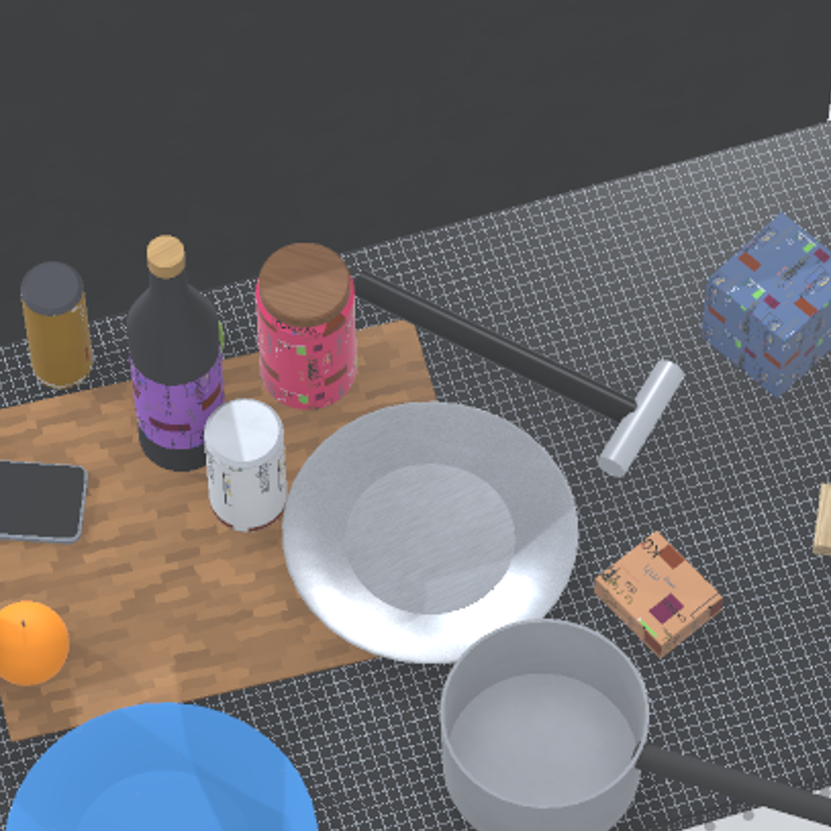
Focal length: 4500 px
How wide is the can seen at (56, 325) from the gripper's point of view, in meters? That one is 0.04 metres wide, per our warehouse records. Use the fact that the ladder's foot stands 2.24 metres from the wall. 0.04
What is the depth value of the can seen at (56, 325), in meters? 3.04
